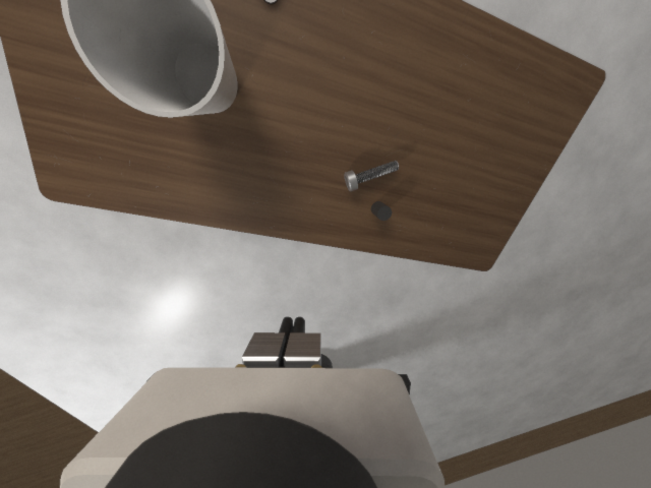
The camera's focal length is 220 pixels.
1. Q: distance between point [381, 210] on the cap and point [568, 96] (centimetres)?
26.3
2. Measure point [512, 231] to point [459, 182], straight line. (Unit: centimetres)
13.3
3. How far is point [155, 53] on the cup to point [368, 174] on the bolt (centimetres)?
21.4
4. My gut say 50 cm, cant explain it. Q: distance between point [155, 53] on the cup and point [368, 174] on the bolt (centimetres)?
21.4
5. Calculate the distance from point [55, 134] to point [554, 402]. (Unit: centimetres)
109.5
